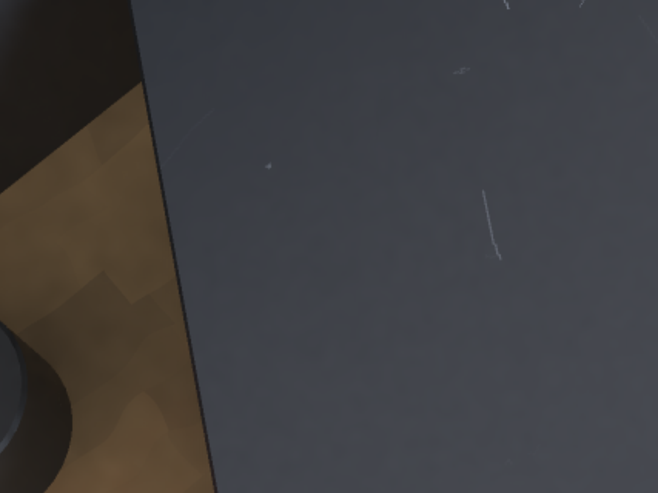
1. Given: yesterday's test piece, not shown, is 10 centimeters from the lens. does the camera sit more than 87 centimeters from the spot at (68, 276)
yes
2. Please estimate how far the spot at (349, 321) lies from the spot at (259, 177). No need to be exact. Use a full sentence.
From the spot at (349, 321) to the spot at (259, 177) it is 3 centimeters.
